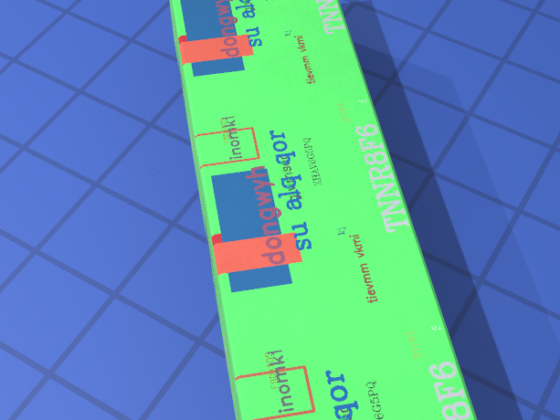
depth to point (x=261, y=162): 8in
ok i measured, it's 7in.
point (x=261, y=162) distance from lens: 7in
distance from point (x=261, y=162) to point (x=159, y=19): 4in
